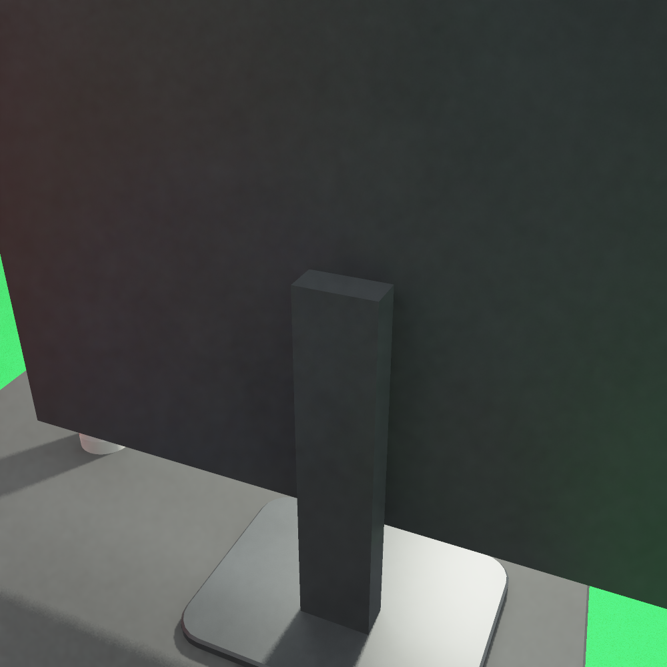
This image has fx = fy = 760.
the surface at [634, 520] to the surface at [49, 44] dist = 46 cm
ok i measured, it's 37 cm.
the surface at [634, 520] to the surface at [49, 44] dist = 37 cm
